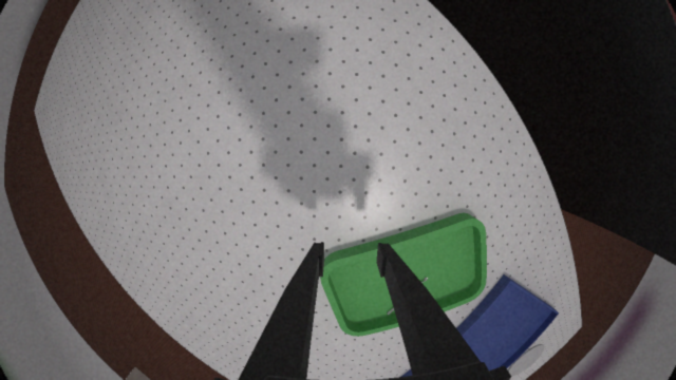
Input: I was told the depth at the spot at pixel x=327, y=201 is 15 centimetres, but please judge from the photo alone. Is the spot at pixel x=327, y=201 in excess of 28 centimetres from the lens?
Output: No
